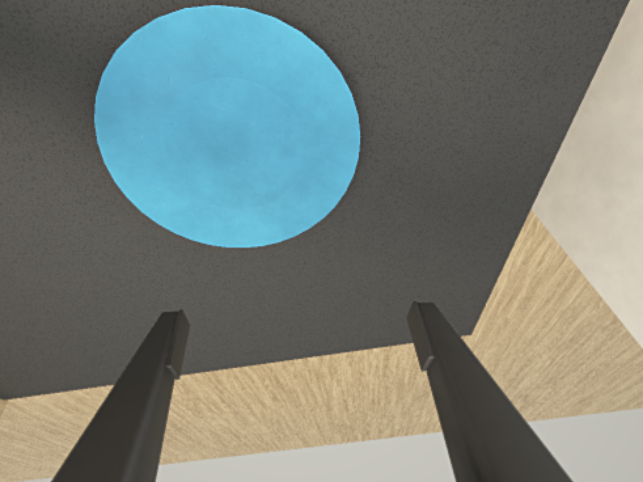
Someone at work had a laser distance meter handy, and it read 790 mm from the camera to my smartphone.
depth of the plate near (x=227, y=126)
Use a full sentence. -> The camera sees the plate near (x=227, y=126) at a depth of 349 mm.
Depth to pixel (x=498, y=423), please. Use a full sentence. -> The z-distance from the camera to pixel (x=498, y=423) is 89 mm.
